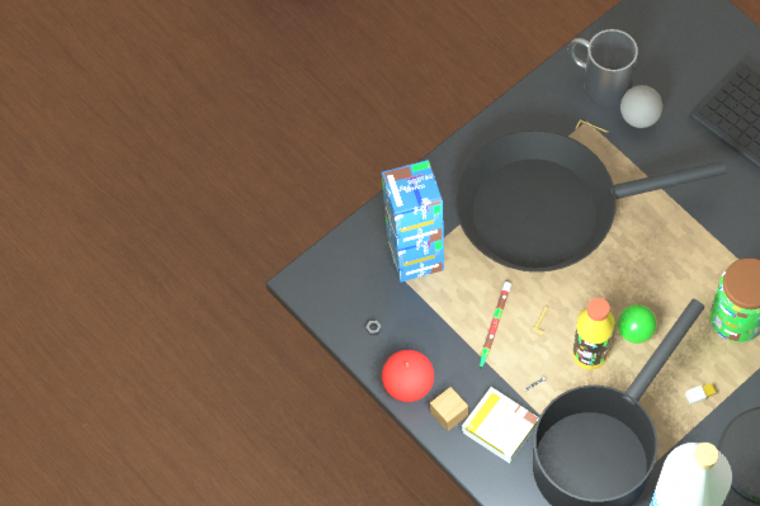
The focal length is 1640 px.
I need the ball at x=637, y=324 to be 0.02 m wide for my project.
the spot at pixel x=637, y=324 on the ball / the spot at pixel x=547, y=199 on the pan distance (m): 0.26
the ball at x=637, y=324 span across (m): 0.05
